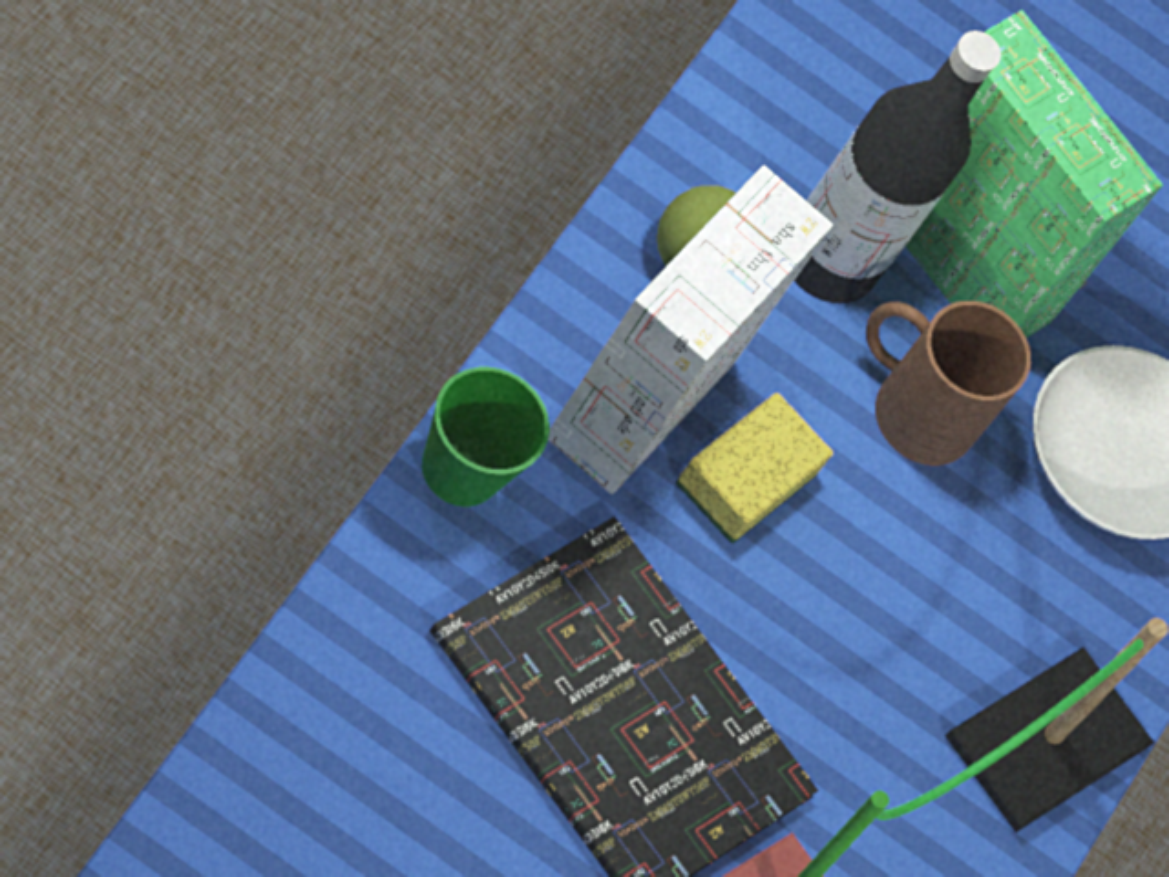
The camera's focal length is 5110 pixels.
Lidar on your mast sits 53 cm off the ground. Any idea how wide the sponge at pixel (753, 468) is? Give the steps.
Distance from the camera ≈ 356.5 cm
Edge pixels: (725, 432), (783, 502)
Apparent span = √((783 − 725)² + (502 − 432)²) = 91 px
True span = distance from the camera × apparent span ÷ focal length = 356.5 × 91 ÷ 5110 = 6.3 cm
